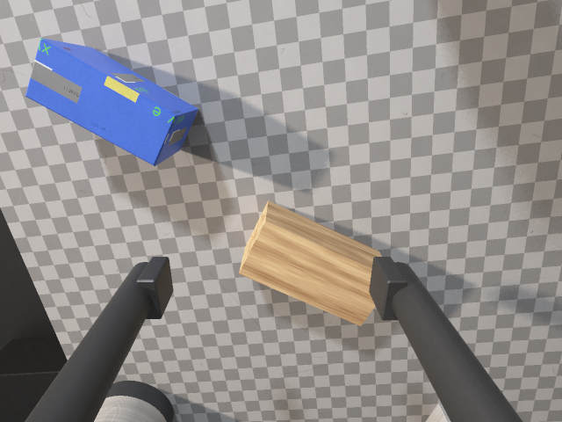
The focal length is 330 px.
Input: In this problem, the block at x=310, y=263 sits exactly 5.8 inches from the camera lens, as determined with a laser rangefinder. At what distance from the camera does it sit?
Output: Based on your figure, 5.8 inches.
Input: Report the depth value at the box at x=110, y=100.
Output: It's 4.6 inches away.
